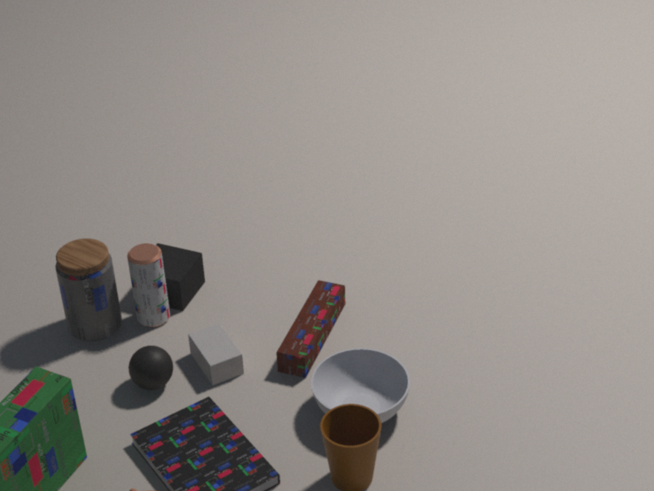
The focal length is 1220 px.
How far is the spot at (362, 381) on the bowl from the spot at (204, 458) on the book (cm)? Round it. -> approx 27 centimeters
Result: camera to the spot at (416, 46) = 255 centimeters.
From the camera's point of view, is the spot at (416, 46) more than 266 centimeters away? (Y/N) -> N.
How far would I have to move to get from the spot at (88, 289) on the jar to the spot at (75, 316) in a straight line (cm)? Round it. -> Straight line: 6 centimeters.
